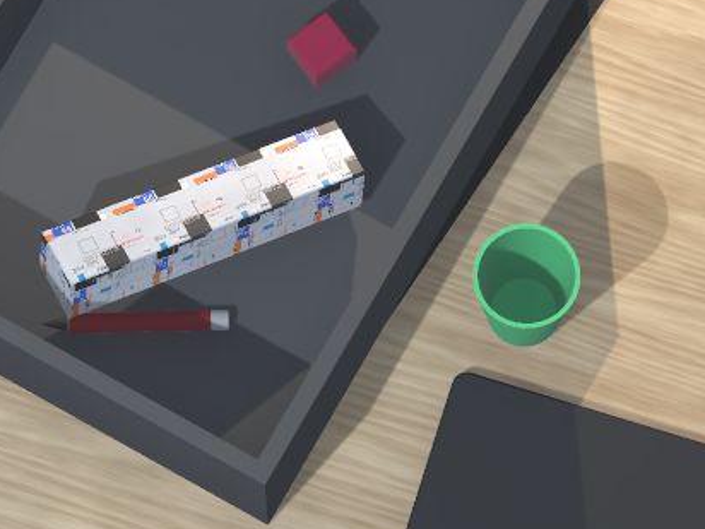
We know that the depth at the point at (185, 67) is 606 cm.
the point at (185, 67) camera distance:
606 cm
